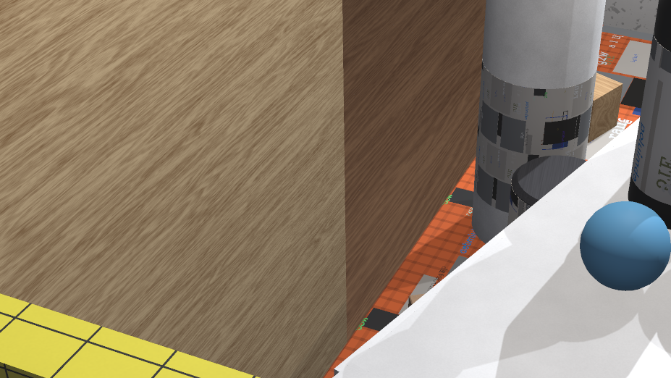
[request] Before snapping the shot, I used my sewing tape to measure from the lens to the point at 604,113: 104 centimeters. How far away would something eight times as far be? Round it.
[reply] 832 centimeters
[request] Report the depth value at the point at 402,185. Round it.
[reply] 252 centimeters
